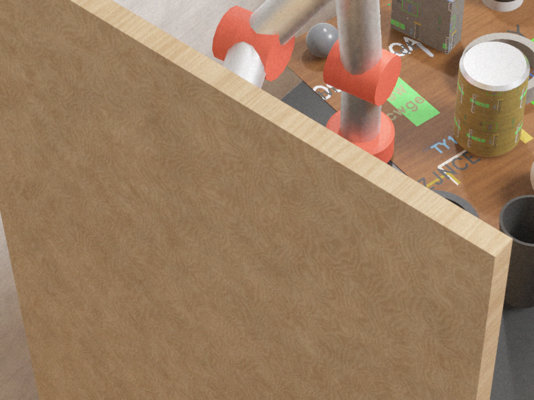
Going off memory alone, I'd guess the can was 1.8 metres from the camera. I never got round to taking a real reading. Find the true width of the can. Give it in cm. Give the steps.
Distance from the camera ≈ 183.2 cm
Endpoints: (456, 94), (524, 103)
Span in the image = √((524 − 456)² + (103 − 94)²) = 69 px
Focal length ≈ 1730 px
Actual span = distance from the camera × span in the image / focal length = 183.2 × 69 / 1730 = 7.3 cm
